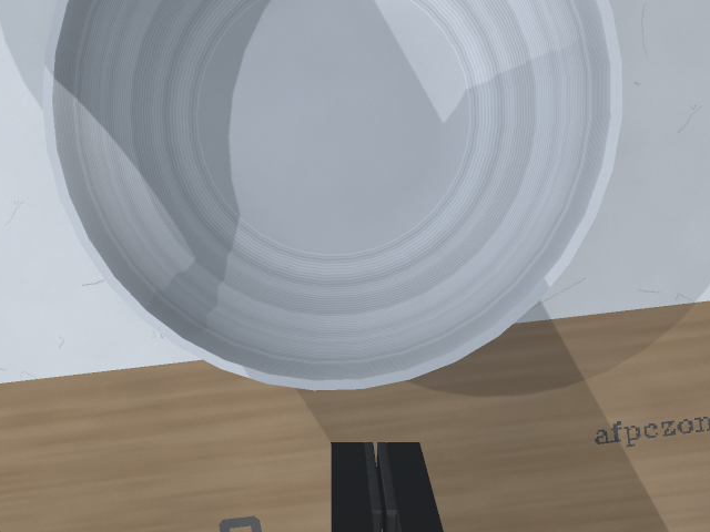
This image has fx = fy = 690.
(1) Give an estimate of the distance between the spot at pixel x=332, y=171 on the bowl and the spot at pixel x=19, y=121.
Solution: 4.4 in.
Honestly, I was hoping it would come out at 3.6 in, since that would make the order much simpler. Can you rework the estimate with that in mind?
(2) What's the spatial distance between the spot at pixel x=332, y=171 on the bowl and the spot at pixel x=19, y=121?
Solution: 4.4 in.
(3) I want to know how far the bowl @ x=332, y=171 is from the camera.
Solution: 9 in.
